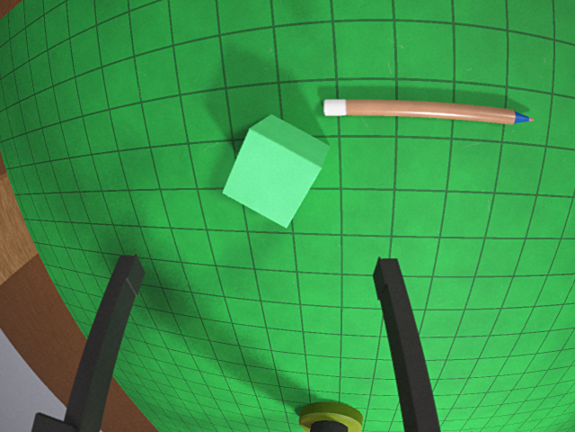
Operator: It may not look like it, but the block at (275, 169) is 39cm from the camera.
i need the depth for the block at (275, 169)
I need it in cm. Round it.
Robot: 39cm
